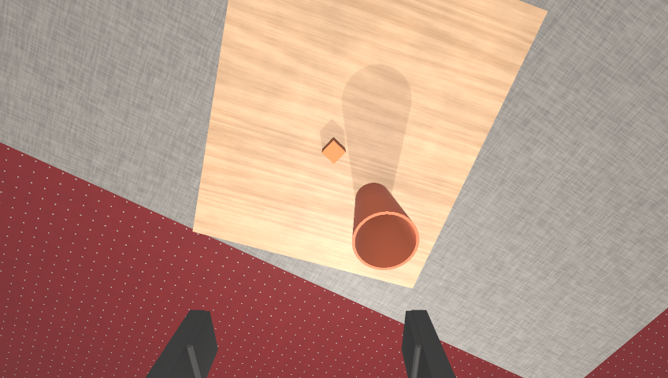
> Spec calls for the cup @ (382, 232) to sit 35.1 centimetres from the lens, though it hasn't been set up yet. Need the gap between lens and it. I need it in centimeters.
Depth: 37.2 centimetres.
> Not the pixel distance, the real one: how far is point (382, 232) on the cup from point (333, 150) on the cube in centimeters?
I'd say 11.7 centimetres.
